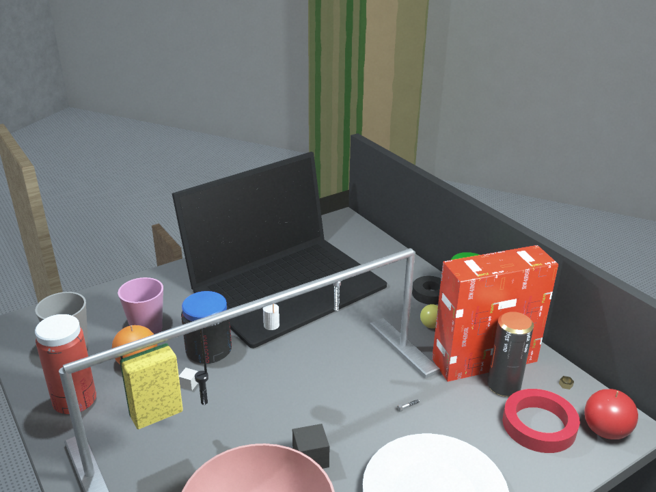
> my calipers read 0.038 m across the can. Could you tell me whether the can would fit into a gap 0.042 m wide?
yes
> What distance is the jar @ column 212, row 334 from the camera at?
In camera coordinates, the jar @ column 212, row 334 has a depth of 0.839 m.
